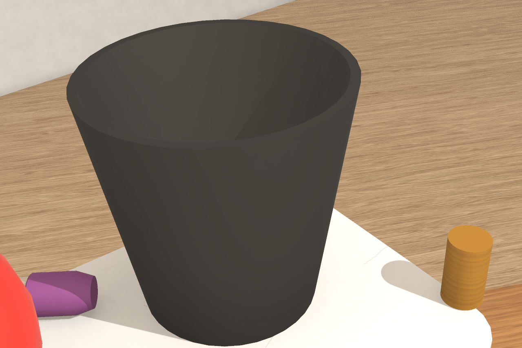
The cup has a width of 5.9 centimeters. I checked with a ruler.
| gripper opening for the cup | 5.9 centimeters |
